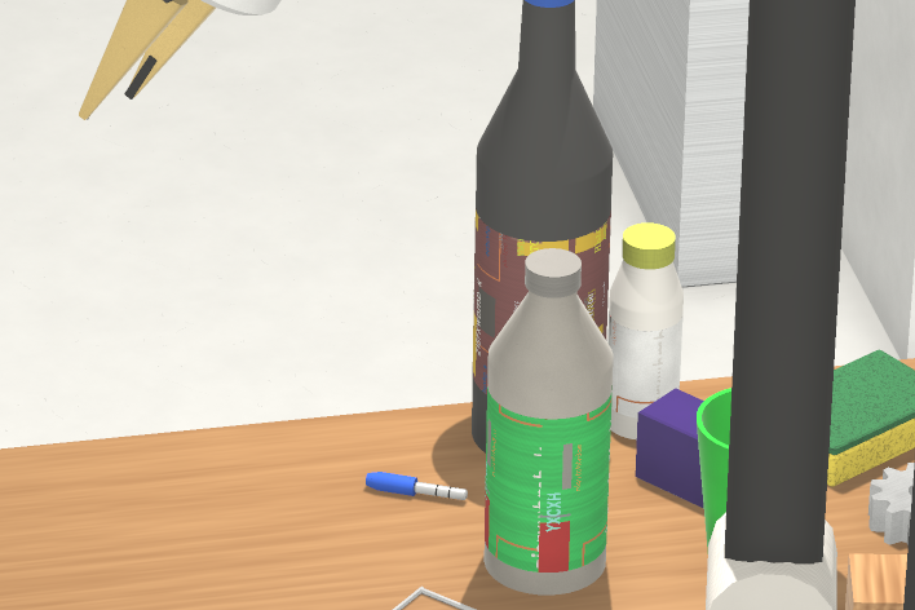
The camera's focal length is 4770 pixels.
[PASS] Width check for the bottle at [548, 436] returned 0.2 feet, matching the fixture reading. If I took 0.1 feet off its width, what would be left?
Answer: 0.1 feet
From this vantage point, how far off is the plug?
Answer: 8.1 feet
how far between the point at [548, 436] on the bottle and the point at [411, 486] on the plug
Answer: 0.5 feet
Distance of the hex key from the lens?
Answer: 7.8 feet
